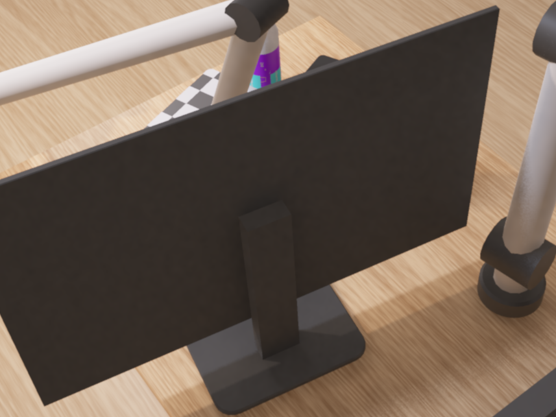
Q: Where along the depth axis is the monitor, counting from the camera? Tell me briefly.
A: 1.056 m, roughly.
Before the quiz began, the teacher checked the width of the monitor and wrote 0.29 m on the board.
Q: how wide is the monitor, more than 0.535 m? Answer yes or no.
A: no
